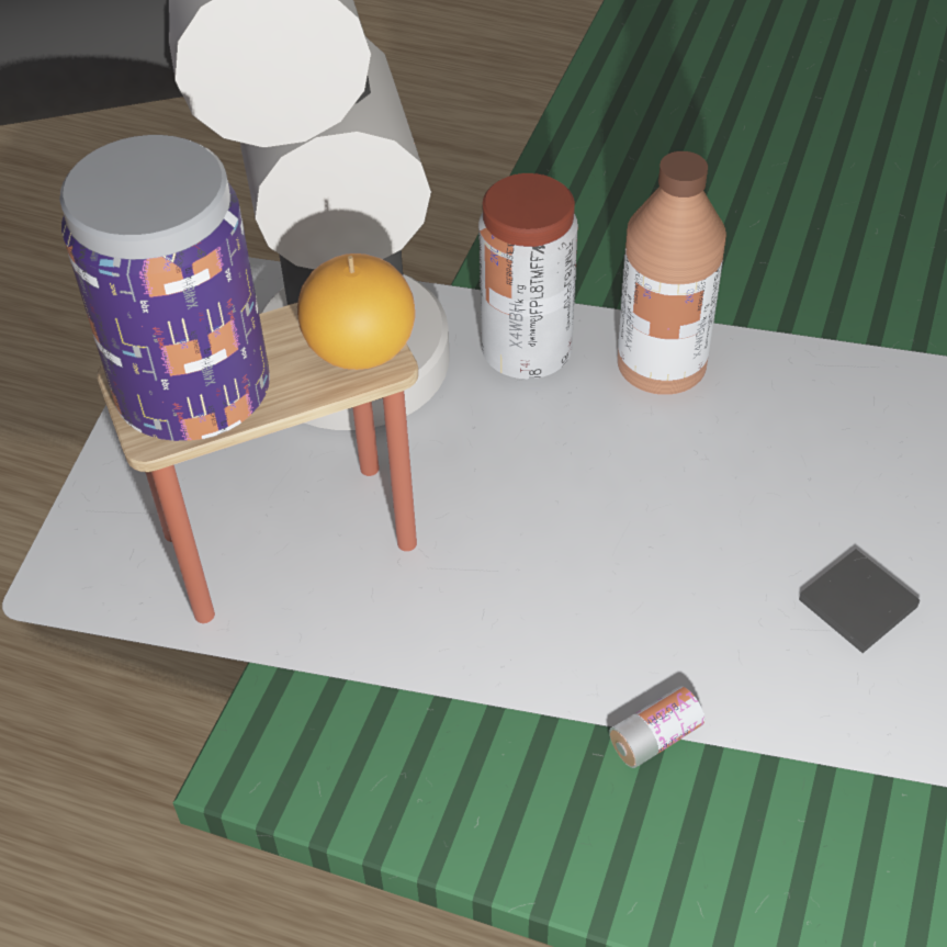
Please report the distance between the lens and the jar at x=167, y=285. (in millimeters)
695mm
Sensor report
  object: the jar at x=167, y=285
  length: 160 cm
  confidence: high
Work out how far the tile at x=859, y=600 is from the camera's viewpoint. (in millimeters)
902mm
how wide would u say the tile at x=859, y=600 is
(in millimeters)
53mm
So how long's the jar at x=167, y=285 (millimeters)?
It looks closer to 160mm, so I'd double-check that 160 cm.
